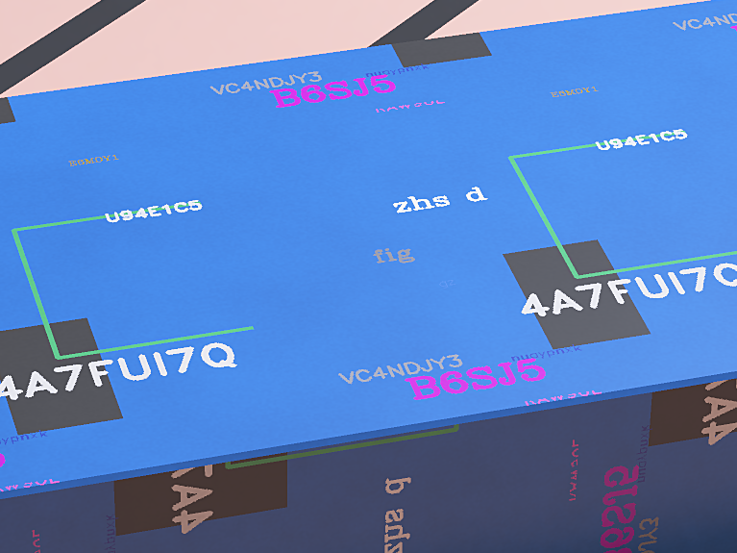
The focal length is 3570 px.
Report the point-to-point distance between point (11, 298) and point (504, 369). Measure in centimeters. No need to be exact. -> 8 cm
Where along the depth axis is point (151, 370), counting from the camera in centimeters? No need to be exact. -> 56 cm
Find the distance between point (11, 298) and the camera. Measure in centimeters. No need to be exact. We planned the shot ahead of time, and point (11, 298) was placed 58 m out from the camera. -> About 58 cm, going by the photo. Is 58 m a typo?
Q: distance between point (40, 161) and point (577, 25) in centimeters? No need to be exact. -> 10 cm
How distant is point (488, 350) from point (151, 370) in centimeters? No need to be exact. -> 5 cm
